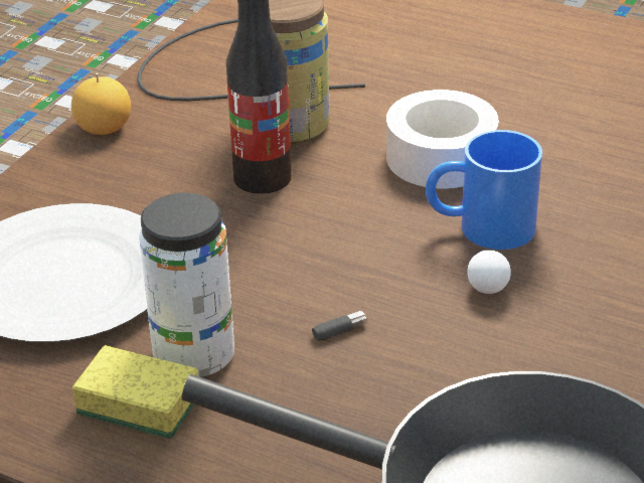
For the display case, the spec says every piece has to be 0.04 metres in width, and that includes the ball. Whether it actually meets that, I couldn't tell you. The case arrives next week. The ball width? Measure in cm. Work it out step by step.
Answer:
Distance from the camera ~ 132.8 cm
Opposite edges: (473, 256), (503, 286)
Size in the image = sqrt((503 - 473)**2 + (286 - 256)**2) = 42 px
Focal length ~ 1450 px
True size = distance from the camera * size in the image / focal length = 132.8 * 42 / 1450 = 3.8 cm
